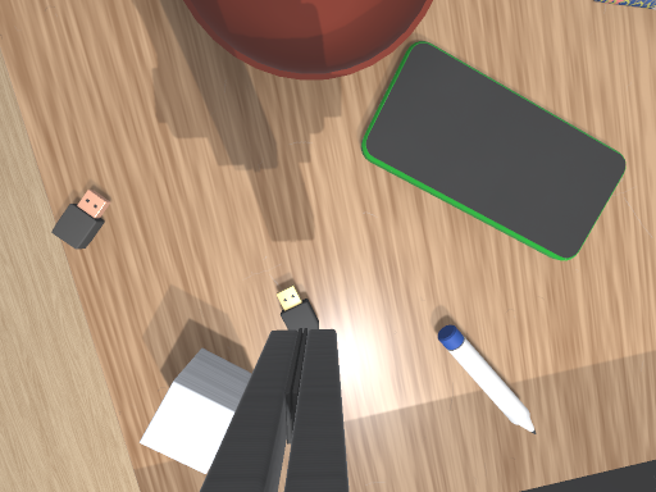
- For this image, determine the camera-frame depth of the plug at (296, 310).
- 17.9 centimetres
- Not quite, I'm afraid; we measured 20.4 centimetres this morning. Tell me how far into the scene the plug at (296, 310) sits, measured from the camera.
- 20.4 centimetres
